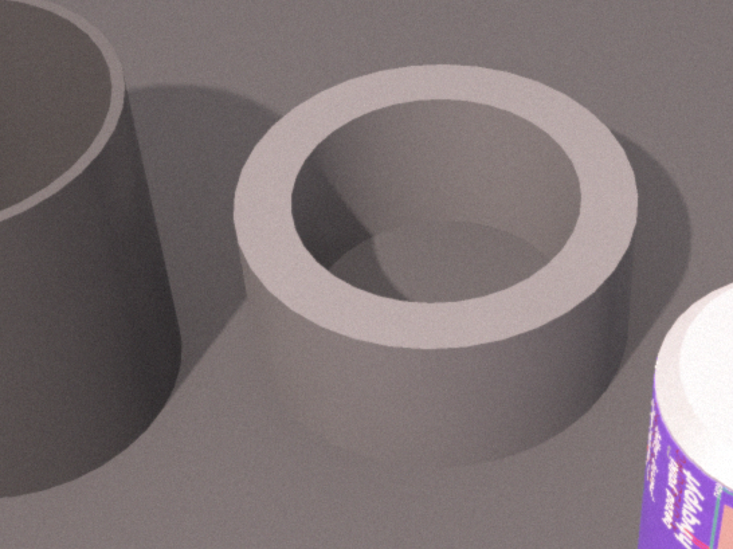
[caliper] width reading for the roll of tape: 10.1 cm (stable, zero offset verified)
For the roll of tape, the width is 10.1 cm.
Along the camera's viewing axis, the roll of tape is 40.9 cm out.
